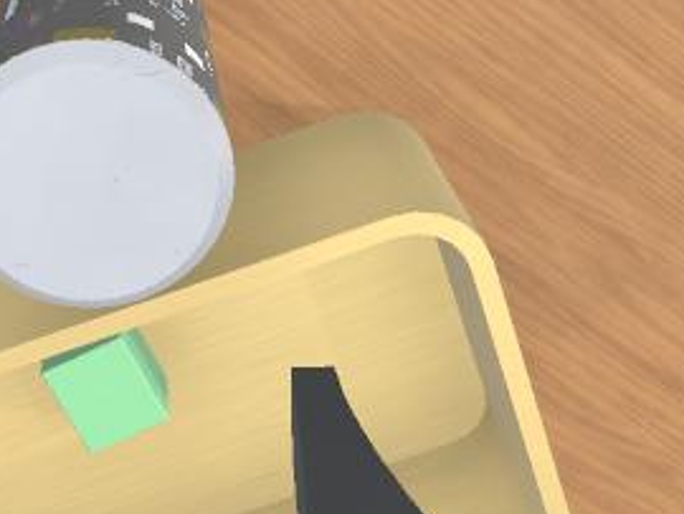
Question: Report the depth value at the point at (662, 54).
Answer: 17 in

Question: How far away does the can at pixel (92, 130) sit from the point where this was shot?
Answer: 11 in

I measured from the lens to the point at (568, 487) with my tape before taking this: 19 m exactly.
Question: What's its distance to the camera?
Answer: I think there's been a mix-up: it looks like 19 in, not 19 m.

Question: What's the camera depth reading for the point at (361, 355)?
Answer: 18 in

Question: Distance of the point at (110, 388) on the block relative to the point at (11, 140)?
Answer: 6 in

